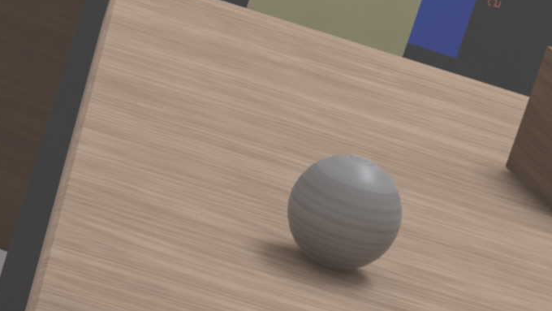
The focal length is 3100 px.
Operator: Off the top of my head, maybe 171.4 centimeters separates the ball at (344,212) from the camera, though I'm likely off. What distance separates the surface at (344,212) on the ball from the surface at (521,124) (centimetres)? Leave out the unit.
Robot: 24.5
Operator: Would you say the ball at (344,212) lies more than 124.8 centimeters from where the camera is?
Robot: Nope
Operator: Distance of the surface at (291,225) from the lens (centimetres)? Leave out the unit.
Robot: 106.9
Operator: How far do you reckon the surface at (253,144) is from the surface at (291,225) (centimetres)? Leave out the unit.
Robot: 13.7
